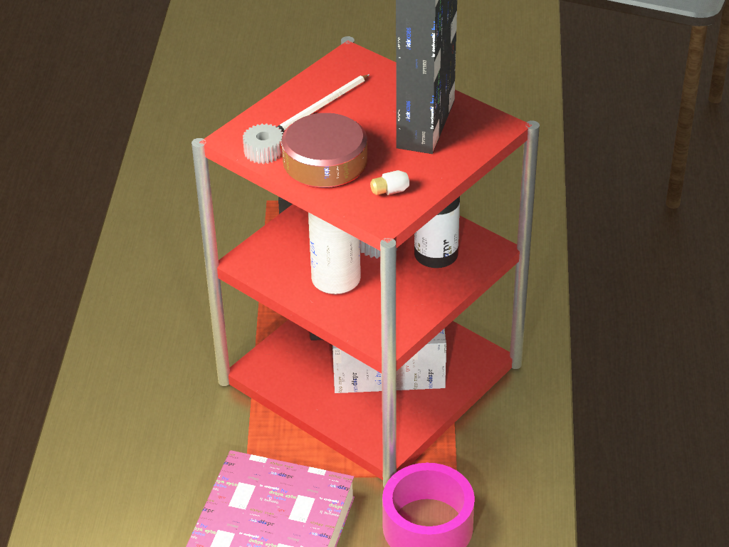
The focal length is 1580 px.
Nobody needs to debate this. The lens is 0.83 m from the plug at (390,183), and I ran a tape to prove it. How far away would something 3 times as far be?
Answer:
Going by the figure you gave, it's 2.49 m.
